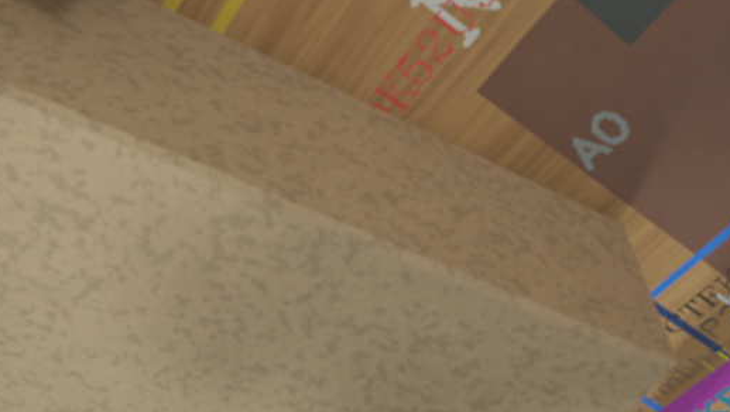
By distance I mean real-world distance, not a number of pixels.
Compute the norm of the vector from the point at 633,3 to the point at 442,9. About 1 inch
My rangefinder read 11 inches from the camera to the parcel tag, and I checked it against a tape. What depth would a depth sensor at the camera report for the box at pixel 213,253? About 3 inches
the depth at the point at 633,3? About 3 inches
